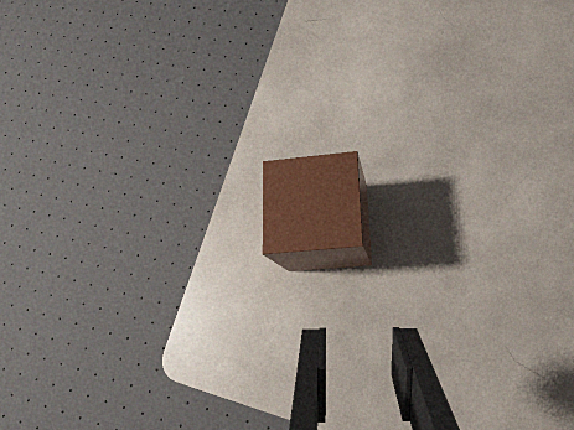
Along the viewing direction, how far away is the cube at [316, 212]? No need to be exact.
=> The camera sees the cube at [316, 212] at a depth of 20 centimetres.
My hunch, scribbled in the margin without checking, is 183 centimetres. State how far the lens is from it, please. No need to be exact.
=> The z-distance from the camera to the cube at [316, 212] is 20 centimetres.
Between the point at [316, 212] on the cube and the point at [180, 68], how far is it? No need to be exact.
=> Taking depth into account, the point at [316, 212] on the cube and the point at [180, 68] are 17 centimetres apart.
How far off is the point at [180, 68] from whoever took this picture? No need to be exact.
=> Along the camera's viewing axis, the point at [180, 68] is 31 centimetres out.
